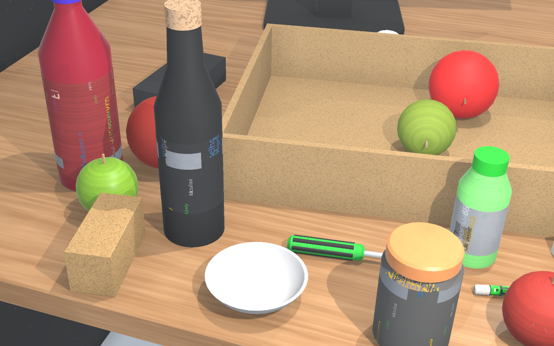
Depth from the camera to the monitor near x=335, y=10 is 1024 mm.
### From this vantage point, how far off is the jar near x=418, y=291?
477 mm

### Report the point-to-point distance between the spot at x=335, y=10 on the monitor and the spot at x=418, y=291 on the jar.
625 mm

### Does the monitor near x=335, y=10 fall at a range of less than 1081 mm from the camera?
Yes

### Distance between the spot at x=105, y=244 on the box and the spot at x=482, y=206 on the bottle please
289 mm

